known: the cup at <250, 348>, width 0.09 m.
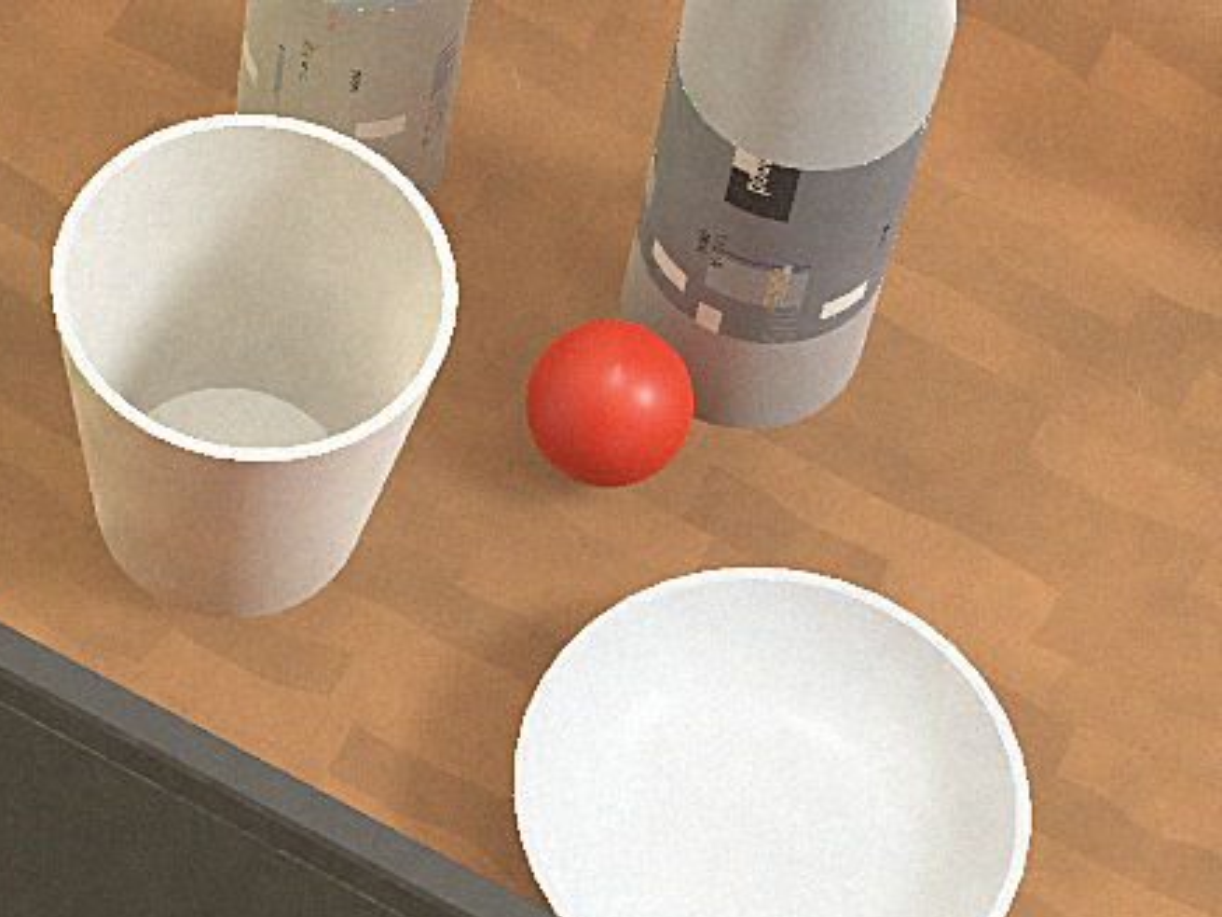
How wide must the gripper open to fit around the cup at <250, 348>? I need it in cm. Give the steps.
True size = 9.0 cm (your figure)
No estimate is needed, so the answer is 9.0 cm.
